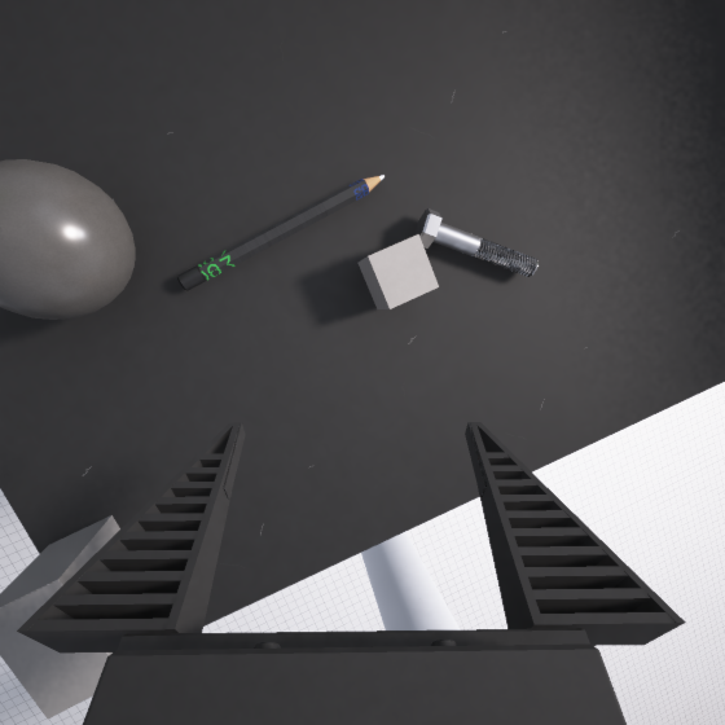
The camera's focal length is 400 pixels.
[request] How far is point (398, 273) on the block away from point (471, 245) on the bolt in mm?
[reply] 54 mm
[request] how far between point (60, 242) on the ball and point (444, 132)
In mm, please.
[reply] 205 mm
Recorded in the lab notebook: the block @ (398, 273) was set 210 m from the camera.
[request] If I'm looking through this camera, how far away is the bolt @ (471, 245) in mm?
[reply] 235 mm
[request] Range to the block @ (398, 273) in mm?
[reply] It looks closer to 214 mm, so I'd double-check that 210 m.
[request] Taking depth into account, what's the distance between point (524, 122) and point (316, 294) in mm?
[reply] 166 mm
